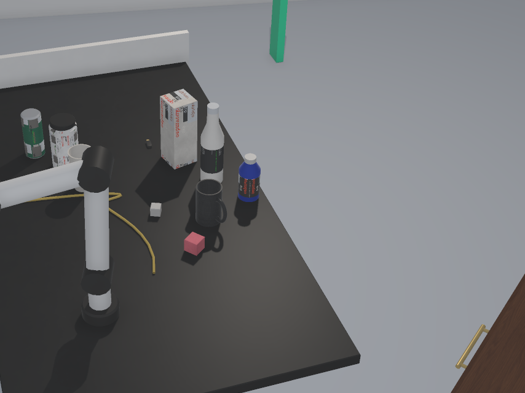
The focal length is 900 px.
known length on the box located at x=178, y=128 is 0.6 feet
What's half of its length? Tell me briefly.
It works out to 0.3 feet.
